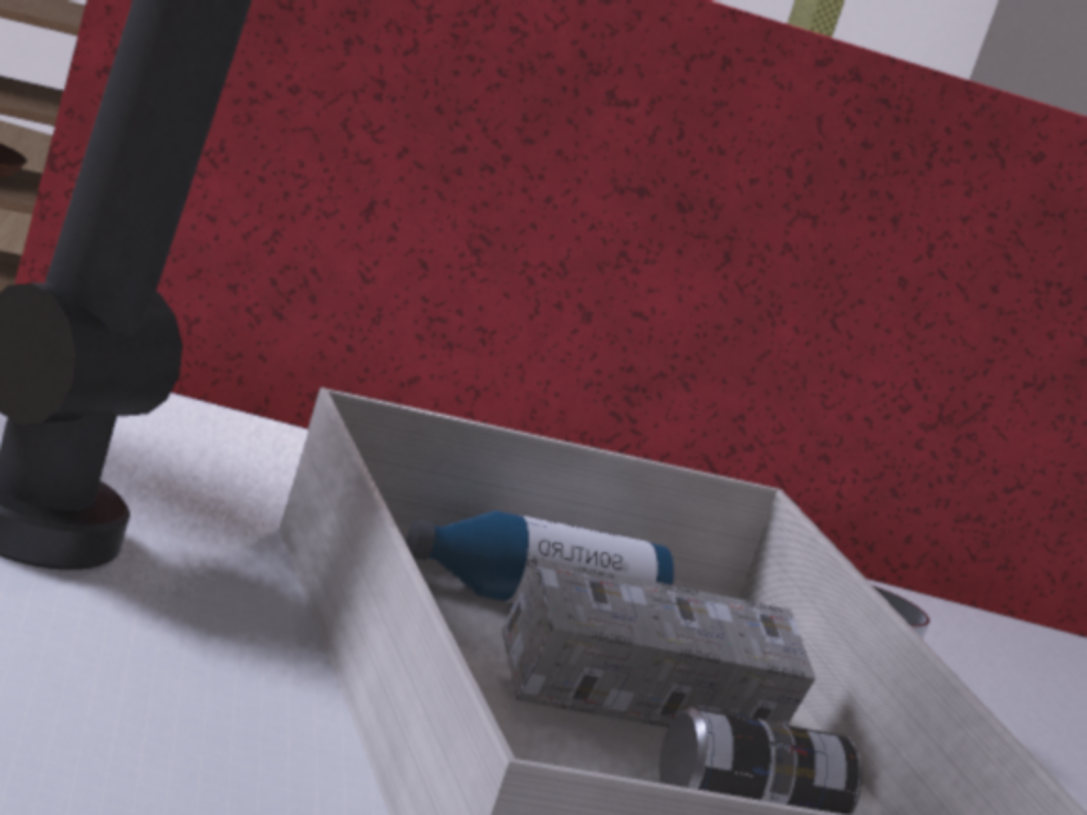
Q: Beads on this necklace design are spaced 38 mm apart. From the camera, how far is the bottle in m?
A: 1.72 m
